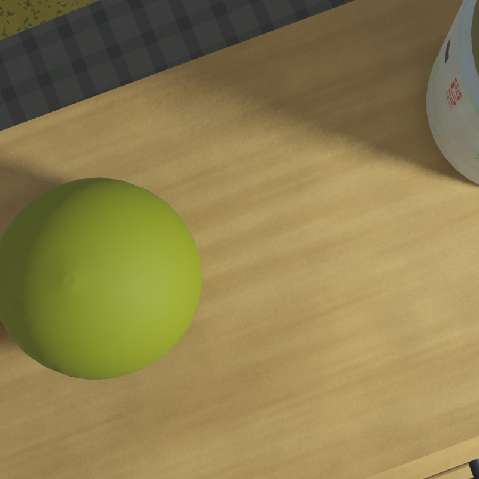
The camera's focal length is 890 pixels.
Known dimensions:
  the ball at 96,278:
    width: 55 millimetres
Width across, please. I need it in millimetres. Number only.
55
